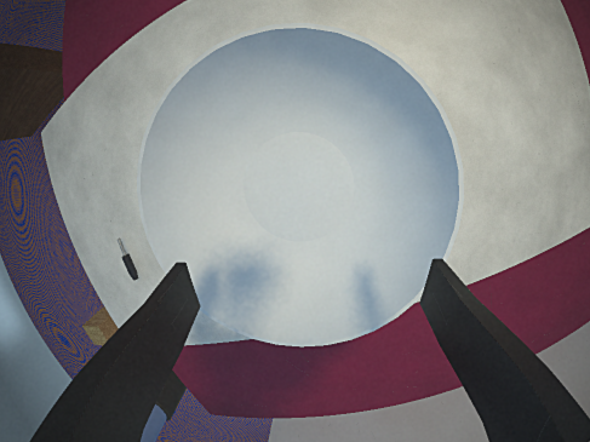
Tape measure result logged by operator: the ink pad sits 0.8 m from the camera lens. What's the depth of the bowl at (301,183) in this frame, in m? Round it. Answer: 0.17
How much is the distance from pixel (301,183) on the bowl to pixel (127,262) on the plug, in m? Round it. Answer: 0.18
